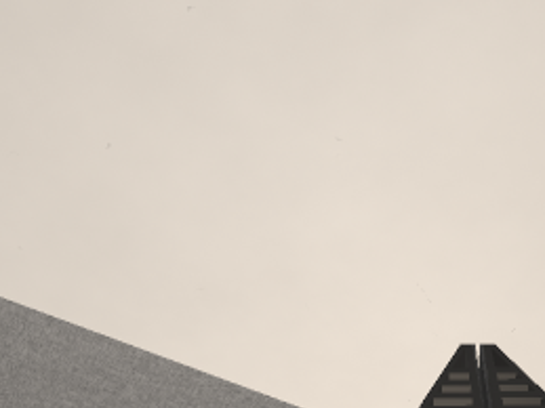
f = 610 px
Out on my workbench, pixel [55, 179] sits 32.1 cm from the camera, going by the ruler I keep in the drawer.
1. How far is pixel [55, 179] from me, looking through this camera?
32.1 cm
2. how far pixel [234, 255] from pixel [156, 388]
145.1 cm
